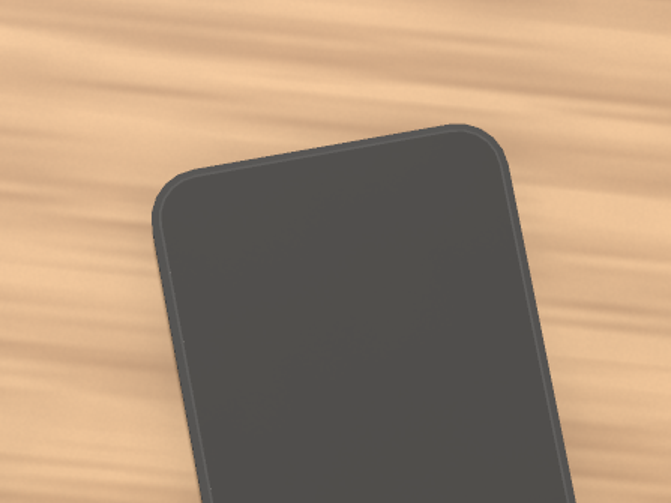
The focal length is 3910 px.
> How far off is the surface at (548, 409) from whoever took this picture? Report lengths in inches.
30.8 inches
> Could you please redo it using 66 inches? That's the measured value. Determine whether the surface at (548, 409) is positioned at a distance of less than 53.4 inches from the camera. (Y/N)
N
